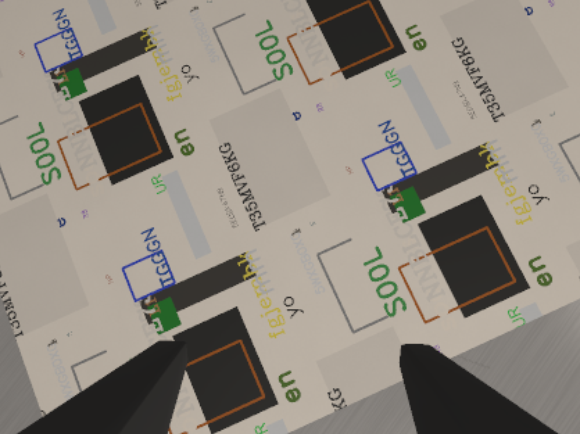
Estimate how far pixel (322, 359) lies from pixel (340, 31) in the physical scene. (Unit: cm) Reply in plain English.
Estimated: 12.8 centimeters.
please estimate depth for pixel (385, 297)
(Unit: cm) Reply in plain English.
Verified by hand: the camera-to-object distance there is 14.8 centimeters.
Depth: 14.8 centimeters.
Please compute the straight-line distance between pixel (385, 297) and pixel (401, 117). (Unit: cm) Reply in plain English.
6.9 centimeters
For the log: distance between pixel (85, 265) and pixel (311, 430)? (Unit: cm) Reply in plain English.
It comes to 10.4 centimeters.
